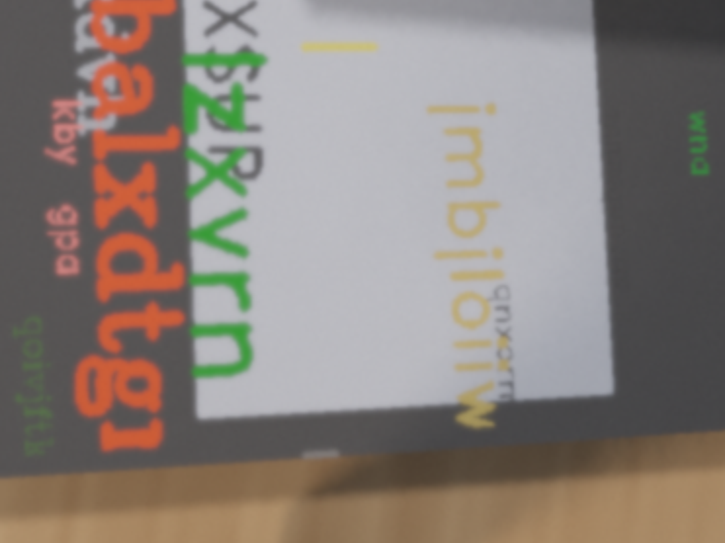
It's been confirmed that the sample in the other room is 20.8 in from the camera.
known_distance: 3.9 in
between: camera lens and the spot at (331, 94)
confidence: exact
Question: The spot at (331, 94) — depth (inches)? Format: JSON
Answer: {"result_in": 3.9}

